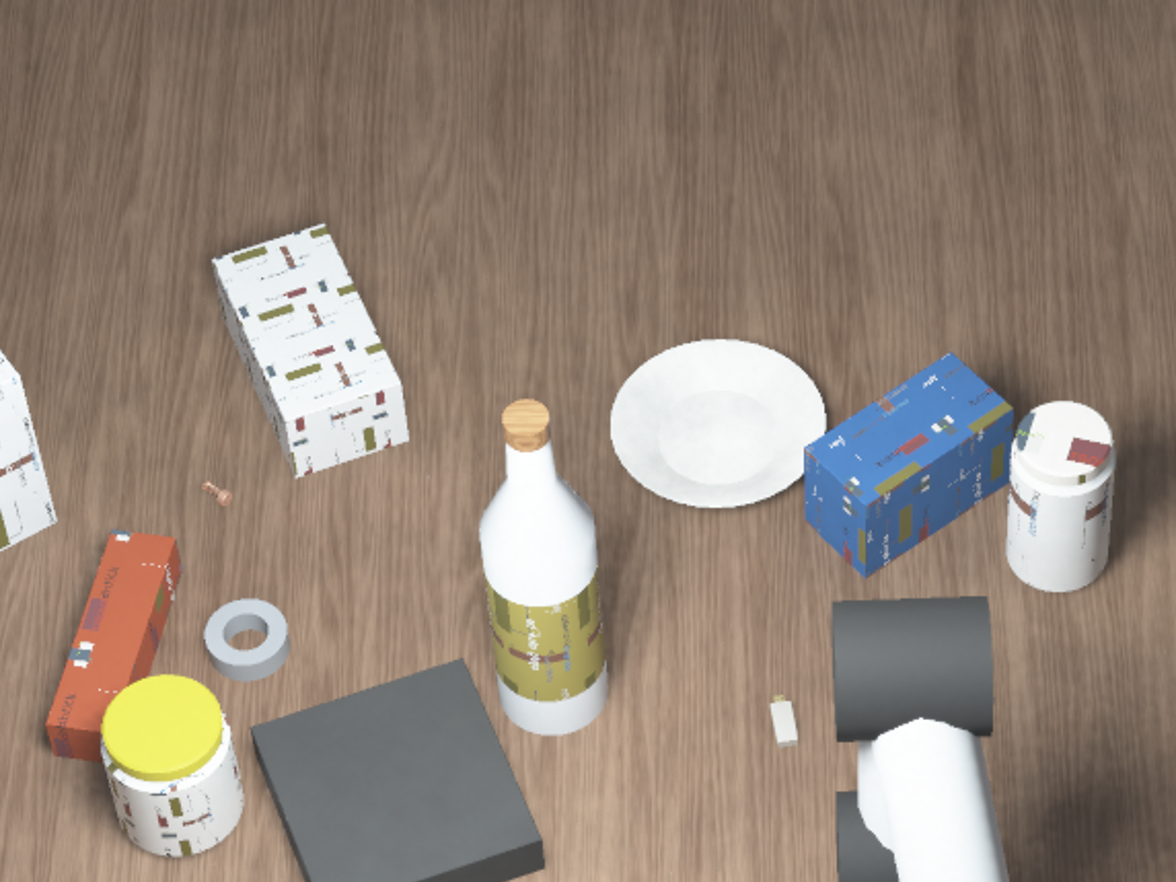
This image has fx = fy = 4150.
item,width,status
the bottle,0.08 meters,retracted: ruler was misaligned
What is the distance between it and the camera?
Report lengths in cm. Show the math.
Actual span ≈ 7.3 cm
Edge pixels: (486, 573), (596, 560)
Span in the image = √((596 - 486)² + (573 - 560)²) = 111 px
Distance from the camera = focal length × actual span / span in the image = 4150 × 7.3 / 111 = 272.9 cm
